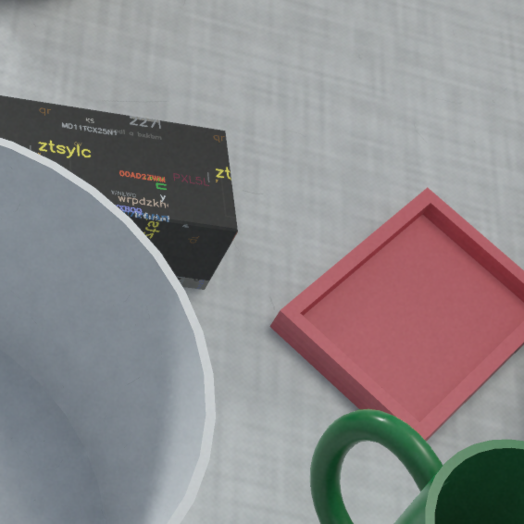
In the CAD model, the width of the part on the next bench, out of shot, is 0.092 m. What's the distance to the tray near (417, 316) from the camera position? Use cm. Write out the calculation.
True size ≈ 6.9 cm
Endpoints: (352, 251), (483, 383)
Size in pixels = √((483 - 352)² + (383 - 251)²) = 186 px
Focal length ≈ 1860 px
Depth = focal length × true size / size in pixels = 1860 × 6.9 / 186 = 69.0 cm
